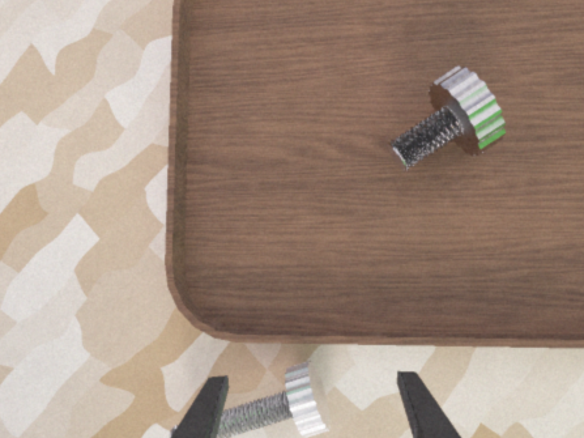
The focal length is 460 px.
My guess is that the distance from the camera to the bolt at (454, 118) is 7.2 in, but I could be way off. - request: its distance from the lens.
About 9.5 in.
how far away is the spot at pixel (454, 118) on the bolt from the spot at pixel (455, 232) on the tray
About 2.7 in.
